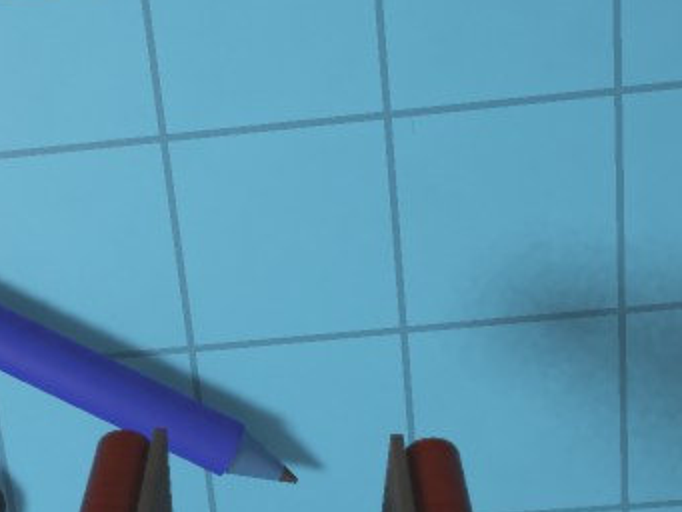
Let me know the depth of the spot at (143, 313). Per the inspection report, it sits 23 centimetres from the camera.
Using the given value, 23 centimetres.
